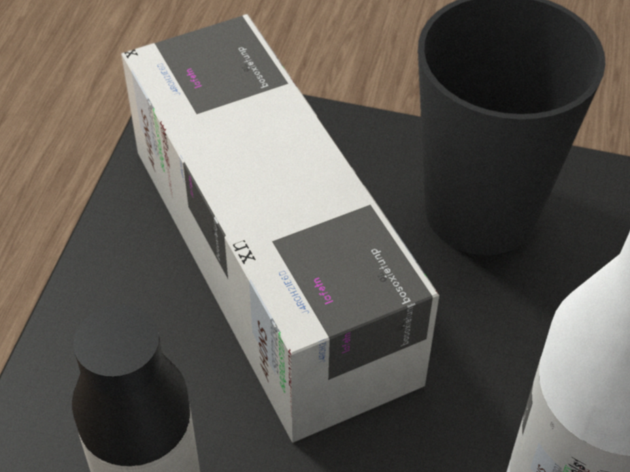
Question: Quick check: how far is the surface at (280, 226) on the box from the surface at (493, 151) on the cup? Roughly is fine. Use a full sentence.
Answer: Going straight from the surface at (280, 226) on the box to the surface at (493, 151) on the cup covers 10 centimetres.

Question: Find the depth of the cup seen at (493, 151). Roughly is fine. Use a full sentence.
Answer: The range from the camera to the cup seen at (493, 151) is 52 centimetres.

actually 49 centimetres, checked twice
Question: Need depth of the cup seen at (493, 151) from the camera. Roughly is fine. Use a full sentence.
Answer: Measured from the camera, the cup seen at (493, 151) is 49 centimetres away.

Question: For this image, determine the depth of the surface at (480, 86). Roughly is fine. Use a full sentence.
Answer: The distance from the camera to the surface at (480, 86) is 55 centimetres.

